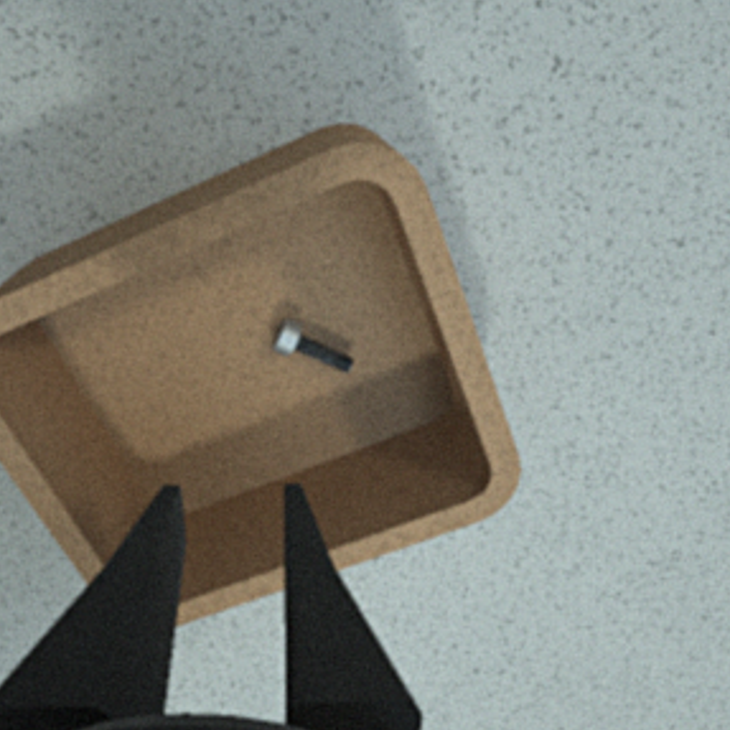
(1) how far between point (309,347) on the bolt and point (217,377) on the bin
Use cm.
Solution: about 3.3 cm
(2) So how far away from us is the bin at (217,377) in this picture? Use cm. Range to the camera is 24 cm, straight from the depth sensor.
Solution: 24 cm
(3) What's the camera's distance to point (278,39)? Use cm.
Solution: about 20.4 cm
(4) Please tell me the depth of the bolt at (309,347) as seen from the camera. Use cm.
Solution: about 23 cm
